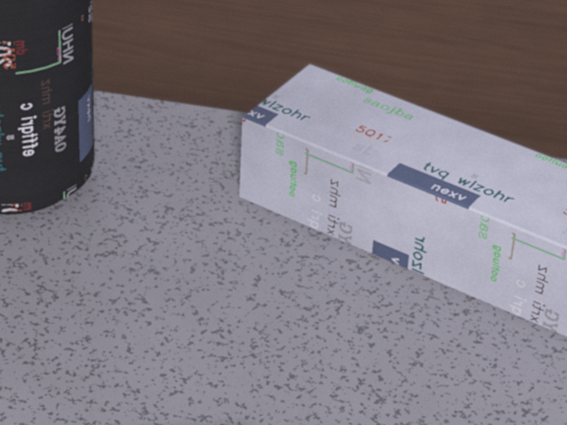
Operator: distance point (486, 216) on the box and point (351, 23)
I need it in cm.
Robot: 160.2 cm
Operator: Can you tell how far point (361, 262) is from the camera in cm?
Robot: 73.8 cm
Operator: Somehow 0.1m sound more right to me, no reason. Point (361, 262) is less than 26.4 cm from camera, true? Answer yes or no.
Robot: no
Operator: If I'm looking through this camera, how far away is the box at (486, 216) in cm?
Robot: 70.1 cm
